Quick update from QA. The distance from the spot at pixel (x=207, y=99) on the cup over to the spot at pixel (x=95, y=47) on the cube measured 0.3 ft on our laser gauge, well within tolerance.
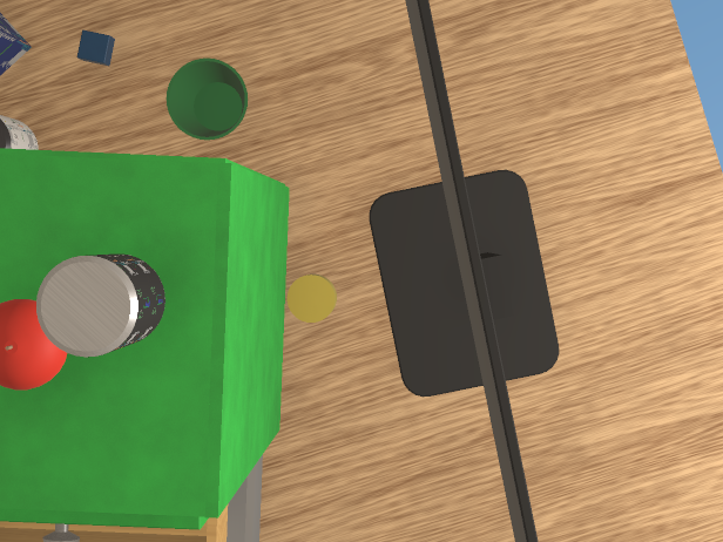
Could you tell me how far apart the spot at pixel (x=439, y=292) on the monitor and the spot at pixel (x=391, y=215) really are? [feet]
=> 0.2 ft.
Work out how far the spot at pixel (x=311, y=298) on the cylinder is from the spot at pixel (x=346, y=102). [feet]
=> 0.5 ft.
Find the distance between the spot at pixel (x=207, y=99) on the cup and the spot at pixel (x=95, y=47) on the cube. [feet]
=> 0.3 ft.
